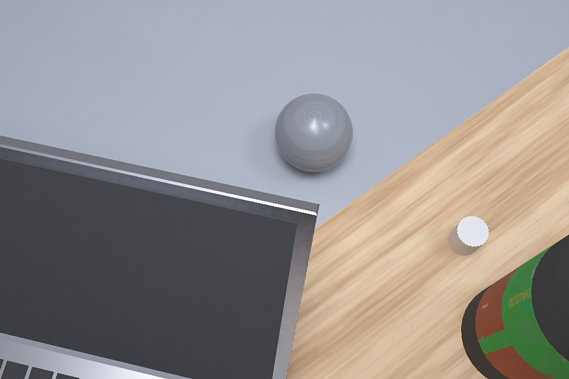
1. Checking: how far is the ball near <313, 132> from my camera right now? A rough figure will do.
48 cm
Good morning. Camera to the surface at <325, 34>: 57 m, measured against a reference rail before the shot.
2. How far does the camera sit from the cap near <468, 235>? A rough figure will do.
48 cm
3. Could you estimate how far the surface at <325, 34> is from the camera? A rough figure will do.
I think there's been a mix-up: it looks like 57 cm, not 57 m.
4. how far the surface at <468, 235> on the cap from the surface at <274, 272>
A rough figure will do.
19 cm
